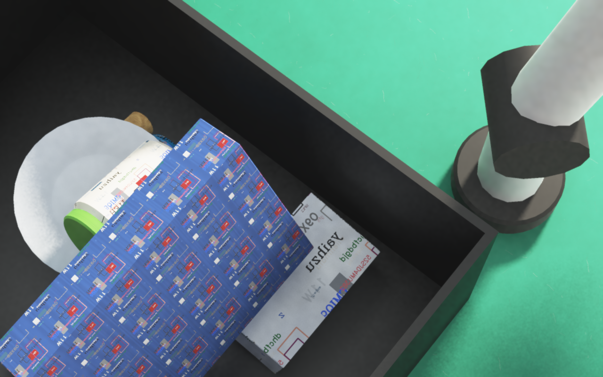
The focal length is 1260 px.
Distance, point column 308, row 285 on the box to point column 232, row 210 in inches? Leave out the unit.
7.5
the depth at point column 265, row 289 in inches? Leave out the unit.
50.3
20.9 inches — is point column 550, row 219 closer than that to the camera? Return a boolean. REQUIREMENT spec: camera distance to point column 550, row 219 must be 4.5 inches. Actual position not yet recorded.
false
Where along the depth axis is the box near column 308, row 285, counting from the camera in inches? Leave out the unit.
52.5
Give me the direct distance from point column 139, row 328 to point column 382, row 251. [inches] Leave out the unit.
14
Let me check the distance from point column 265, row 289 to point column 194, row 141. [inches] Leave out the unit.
7.9
